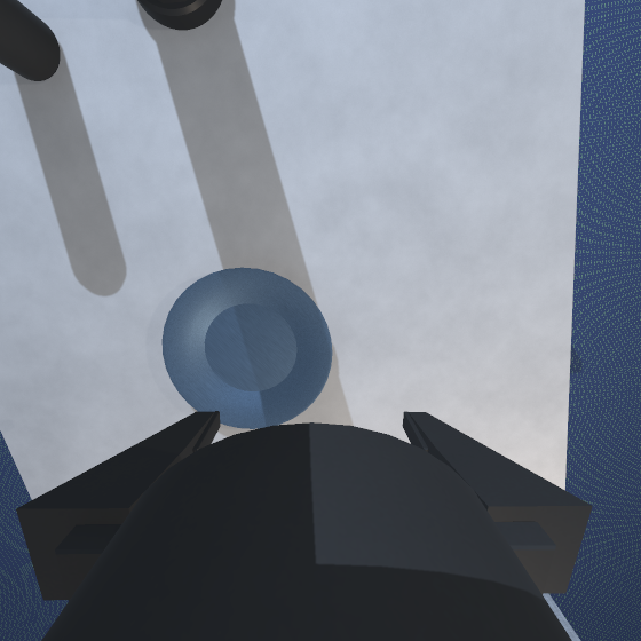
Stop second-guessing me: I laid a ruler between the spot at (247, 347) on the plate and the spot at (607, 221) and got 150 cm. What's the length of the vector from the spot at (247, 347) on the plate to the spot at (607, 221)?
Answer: 150 cm
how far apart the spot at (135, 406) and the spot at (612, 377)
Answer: 177.9 cm
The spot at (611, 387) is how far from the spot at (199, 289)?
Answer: 175.9 cm
